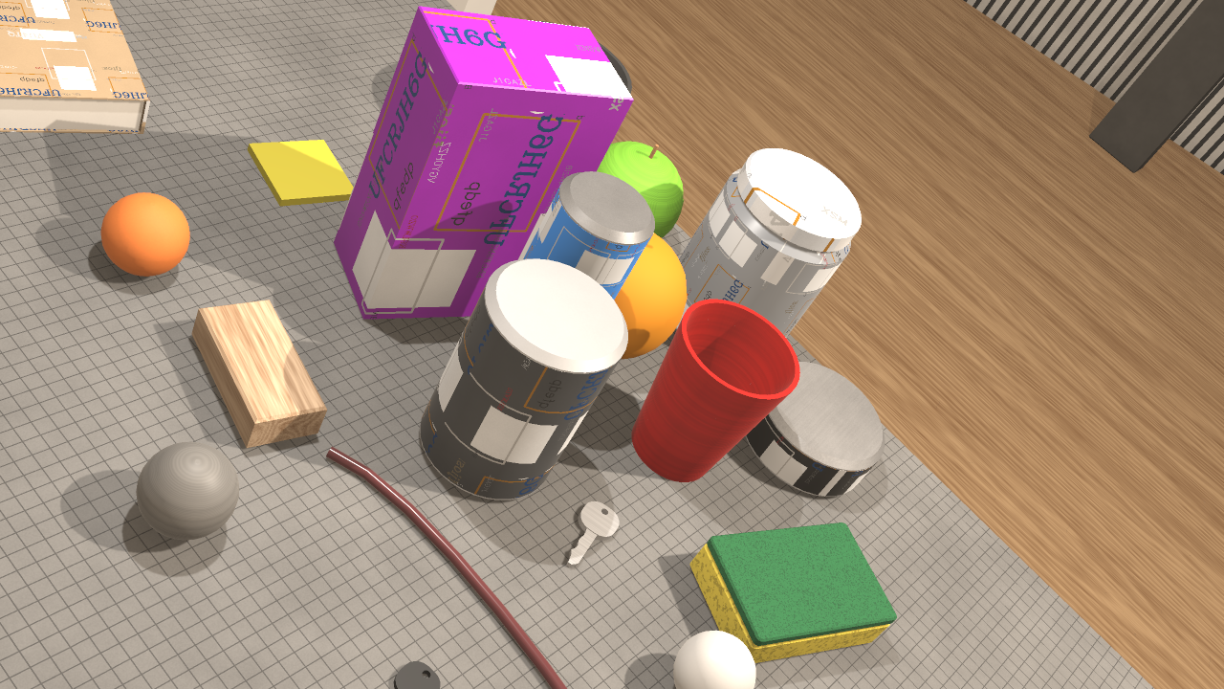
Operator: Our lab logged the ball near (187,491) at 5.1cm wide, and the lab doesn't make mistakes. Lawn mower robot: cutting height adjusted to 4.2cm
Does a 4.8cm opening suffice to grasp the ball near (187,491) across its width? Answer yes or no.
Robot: No.
